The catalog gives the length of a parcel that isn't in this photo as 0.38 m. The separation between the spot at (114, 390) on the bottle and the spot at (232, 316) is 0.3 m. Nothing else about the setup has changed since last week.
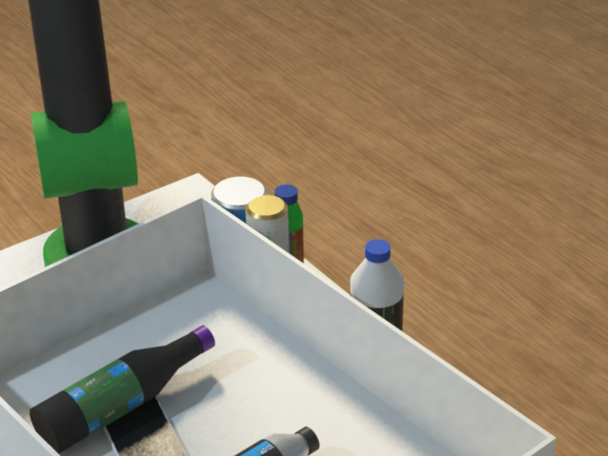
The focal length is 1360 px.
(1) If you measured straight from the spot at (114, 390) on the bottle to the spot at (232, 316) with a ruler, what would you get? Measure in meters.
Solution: It's 0.3 m.
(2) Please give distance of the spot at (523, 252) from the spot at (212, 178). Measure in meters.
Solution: It comes to 1.06 m.
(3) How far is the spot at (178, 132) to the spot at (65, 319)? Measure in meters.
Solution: It comes to 2.68 m.
